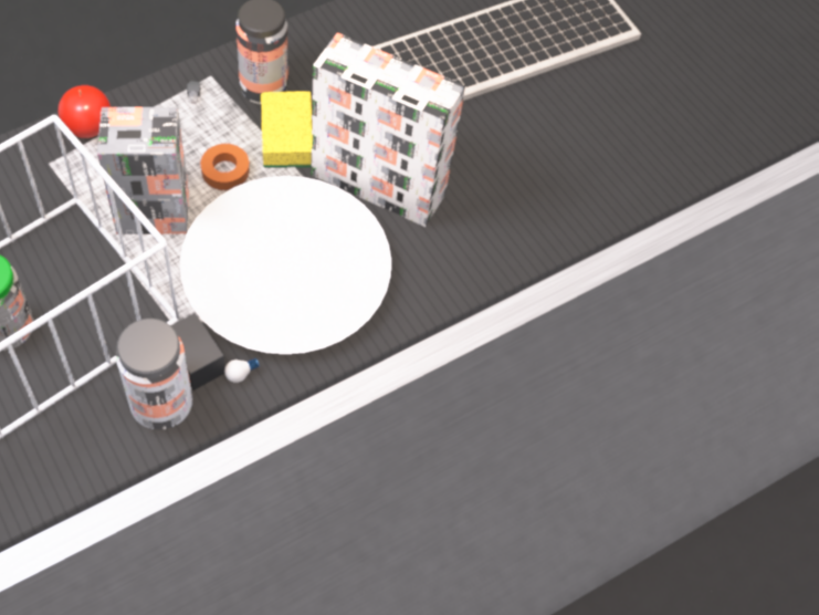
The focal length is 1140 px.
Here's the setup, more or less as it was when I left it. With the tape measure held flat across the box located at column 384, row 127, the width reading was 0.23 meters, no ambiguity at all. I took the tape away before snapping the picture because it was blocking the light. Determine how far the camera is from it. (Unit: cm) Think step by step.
Physical size = 23.0 cm (given)
Edge pixels: (313, 101), (451, 158)
Size in the image = √((451 − 313)² + (158 − 101)²) = 149 px
Distance = focal length × physical size / size in the image = 1140 × 23.0 / 149 = 176.0 cm
